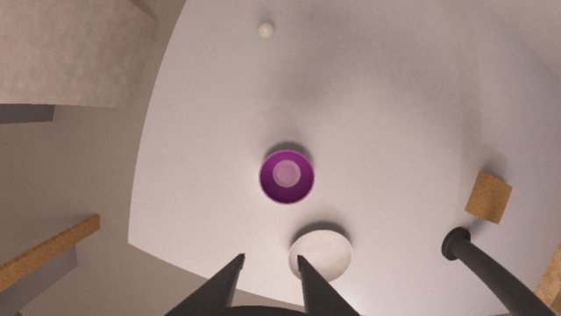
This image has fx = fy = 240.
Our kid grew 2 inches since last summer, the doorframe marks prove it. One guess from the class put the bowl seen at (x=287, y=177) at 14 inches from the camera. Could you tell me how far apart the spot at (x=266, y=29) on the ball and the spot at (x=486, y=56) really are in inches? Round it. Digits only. 22
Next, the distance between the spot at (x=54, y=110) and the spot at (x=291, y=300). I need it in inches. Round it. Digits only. 88
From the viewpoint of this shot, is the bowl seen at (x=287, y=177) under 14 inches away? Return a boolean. False
